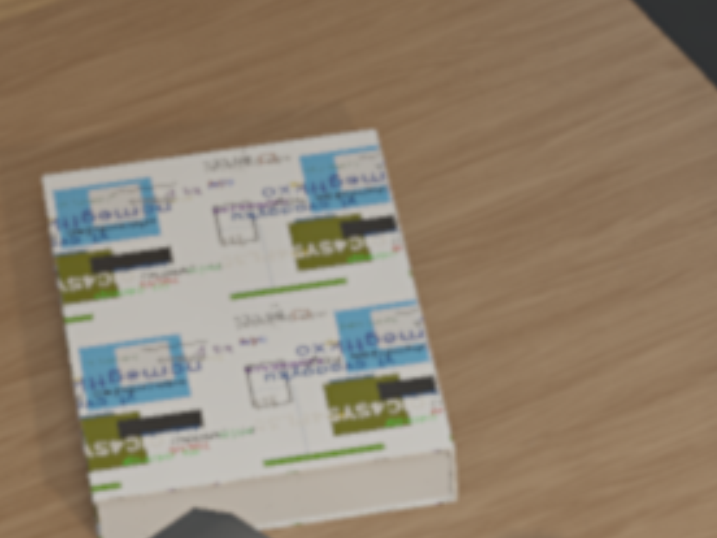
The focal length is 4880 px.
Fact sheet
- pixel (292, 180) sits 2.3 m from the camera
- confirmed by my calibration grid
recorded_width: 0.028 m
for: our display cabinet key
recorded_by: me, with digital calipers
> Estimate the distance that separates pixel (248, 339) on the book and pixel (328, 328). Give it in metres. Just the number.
0.04
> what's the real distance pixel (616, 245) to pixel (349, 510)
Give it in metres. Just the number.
0.22
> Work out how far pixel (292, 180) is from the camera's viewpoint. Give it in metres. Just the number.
2.3
